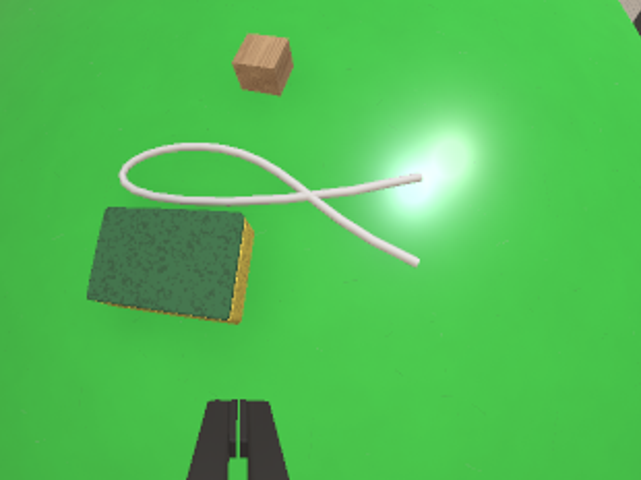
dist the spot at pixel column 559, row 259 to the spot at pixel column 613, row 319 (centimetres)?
approx 6.6 cm

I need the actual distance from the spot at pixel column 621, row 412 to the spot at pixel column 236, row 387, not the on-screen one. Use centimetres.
Estimated: 28.8 cm.

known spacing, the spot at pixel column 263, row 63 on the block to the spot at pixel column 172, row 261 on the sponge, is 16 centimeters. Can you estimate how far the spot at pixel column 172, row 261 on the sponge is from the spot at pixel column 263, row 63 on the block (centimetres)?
No need to estimate: it's 16 cm.

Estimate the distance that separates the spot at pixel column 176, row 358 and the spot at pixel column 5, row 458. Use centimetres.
I get 20.3 cm.

